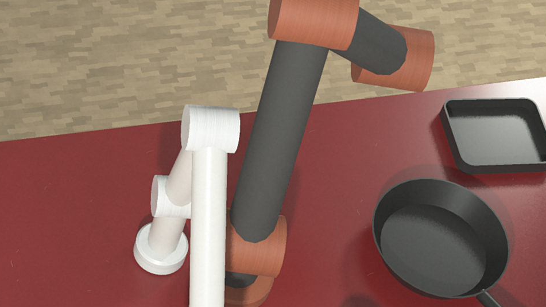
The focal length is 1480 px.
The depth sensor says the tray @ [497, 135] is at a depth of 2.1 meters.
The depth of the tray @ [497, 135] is 2.1 meters.
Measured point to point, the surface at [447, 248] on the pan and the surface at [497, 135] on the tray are 0.2 meters apart.
